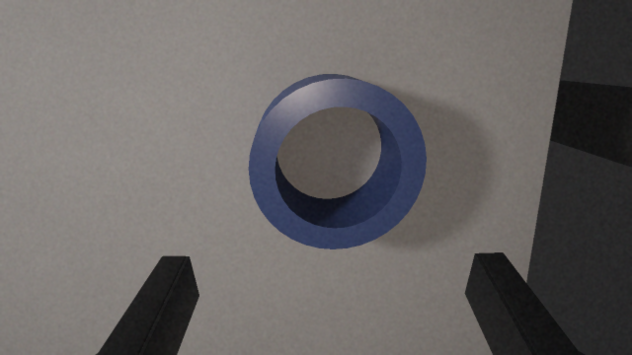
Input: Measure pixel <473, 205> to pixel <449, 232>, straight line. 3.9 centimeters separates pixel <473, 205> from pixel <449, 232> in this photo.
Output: 3.9 centimeters.
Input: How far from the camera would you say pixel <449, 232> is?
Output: 39.8 centimeters.
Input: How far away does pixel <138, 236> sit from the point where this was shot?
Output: 36.8 centimeters.
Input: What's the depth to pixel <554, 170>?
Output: 151 centimeters.
